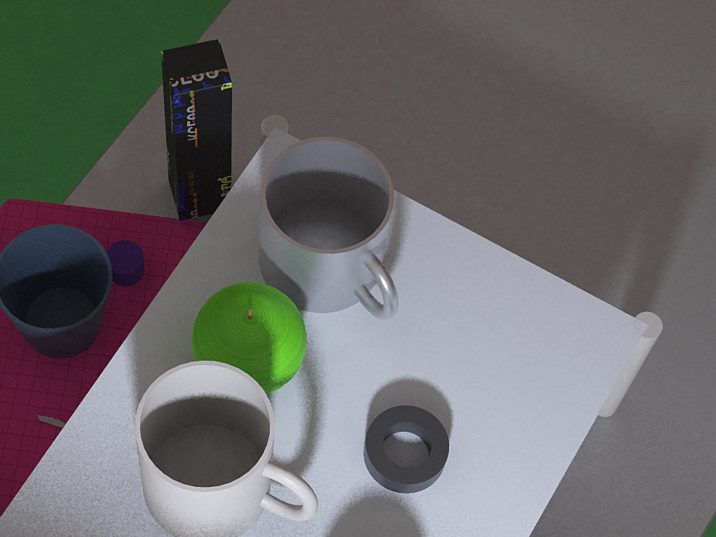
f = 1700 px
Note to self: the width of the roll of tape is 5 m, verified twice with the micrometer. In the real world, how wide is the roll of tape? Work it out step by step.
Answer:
5 m can't be right, so I'll go by the picture.
Distance from the camera ~ 112.5 cm
Opposite edges: (365, 439), (446, 459)
Apparent span = sqrt((446 - 365)**2 + (459 - 439)**2) = 83 px
Physical span = distance from the camera * apparent span / focal length = 112.5 * 83 / 1700 = 5.5 cm
